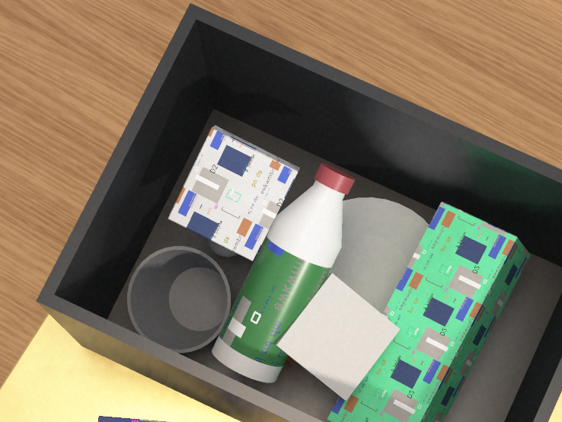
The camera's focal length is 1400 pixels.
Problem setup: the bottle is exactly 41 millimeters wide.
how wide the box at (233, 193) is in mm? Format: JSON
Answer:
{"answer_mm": 56}
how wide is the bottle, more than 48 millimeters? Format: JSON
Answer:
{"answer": false}
